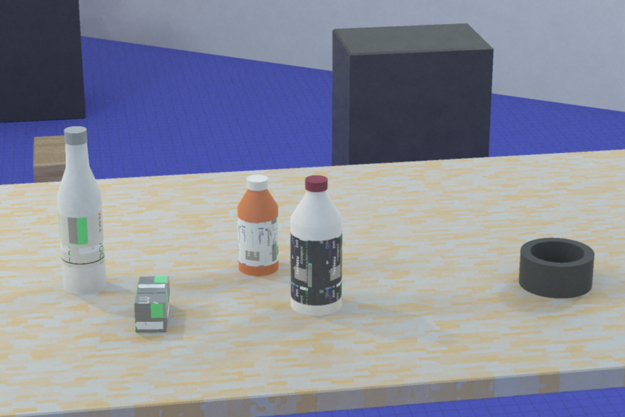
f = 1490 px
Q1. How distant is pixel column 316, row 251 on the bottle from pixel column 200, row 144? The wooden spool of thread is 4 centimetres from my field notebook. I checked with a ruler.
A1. ~270 centimetres

